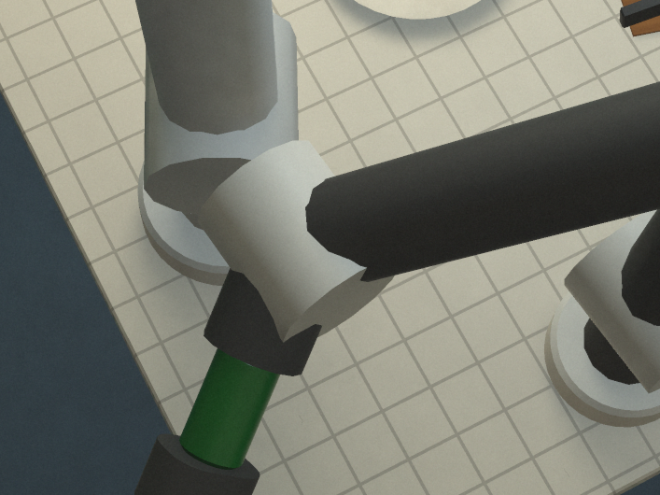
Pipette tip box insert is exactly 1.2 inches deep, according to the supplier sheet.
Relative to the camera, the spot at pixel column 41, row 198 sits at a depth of 72.4 inches.
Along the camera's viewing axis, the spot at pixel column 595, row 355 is 43.6 inches out.
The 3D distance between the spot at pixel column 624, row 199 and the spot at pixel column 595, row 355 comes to 11.9 inches.
